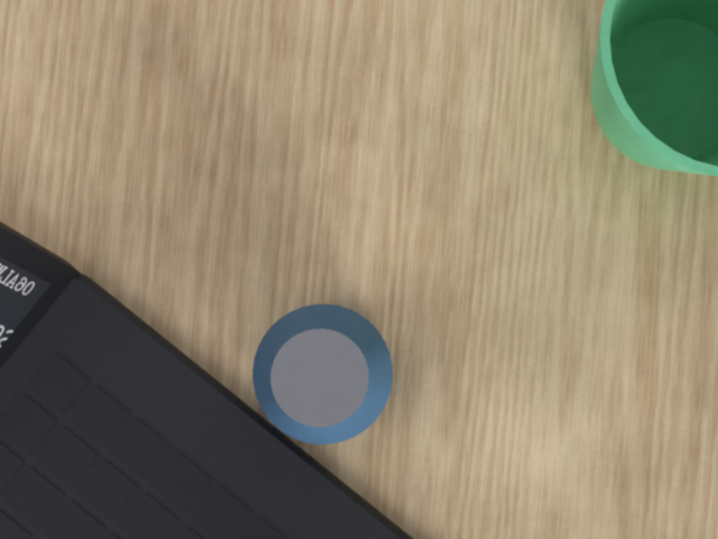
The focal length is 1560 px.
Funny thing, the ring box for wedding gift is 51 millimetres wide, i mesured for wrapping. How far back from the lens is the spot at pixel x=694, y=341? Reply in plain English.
Measured from the camera, the spot at pixel x=694, y=341 is 581 millimetres away.

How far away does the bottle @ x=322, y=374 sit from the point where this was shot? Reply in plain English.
The distance between the lens and the bottle @ x=322, y=374 is 477 millimetres.

